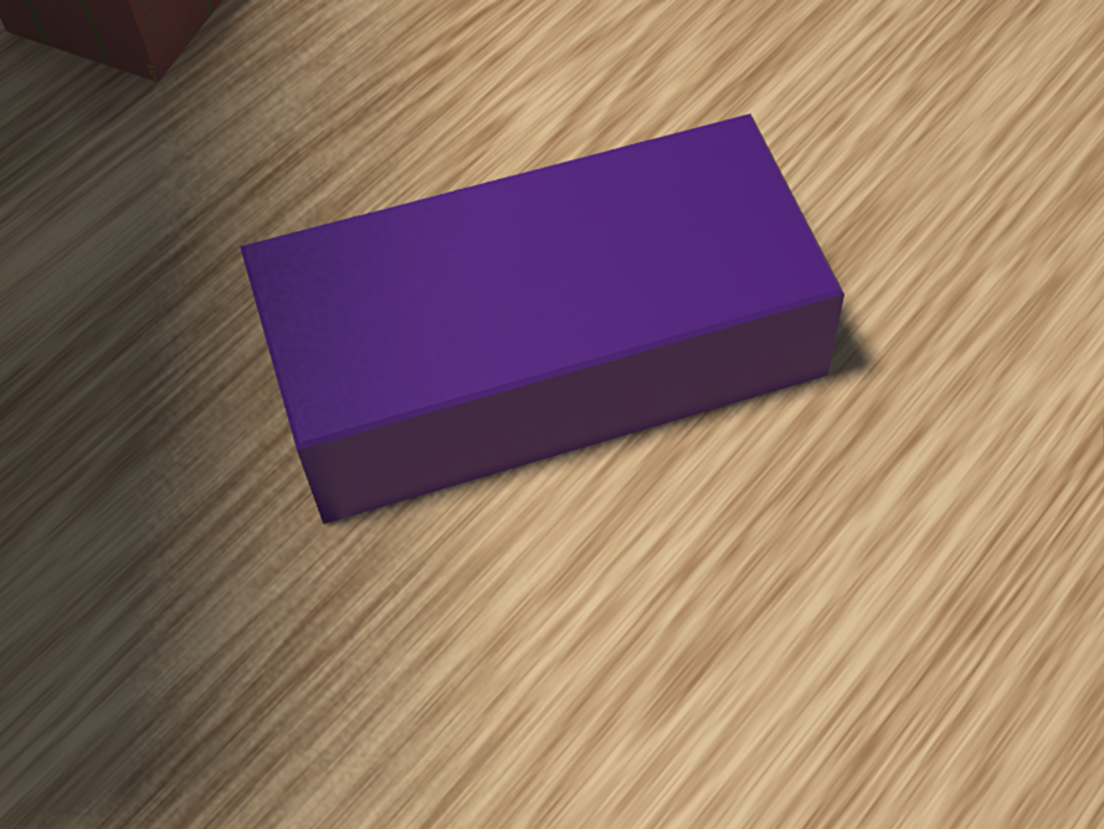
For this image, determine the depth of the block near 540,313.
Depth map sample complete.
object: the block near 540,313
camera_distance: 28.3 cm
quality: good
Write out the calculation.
Depth: about 28.3 cm (as stated)
There's nothing to calculate: the depth is 28.3 cm.
